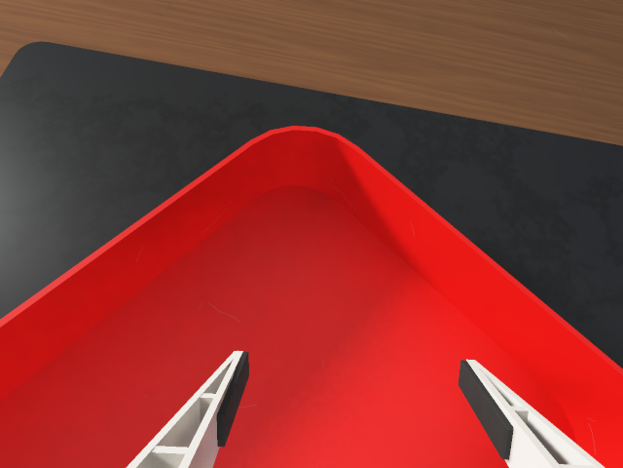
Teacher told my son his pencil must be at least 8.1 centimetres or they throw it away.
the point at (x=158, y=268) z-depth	17.3 centimetres.
